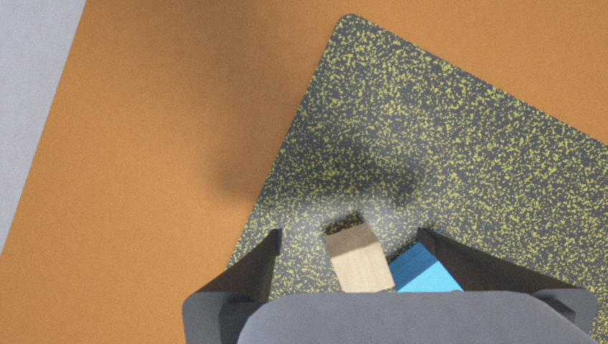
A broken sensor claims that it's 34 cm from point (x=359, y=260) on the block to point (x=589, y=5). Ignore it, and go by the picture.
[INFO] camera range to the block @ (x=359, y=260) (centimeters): 14
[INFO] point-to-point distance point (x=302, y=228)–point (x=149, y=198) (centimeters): 11
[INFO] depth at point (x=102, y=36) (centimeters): 15
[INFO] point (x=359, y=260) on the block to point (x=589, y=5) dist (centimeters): 22
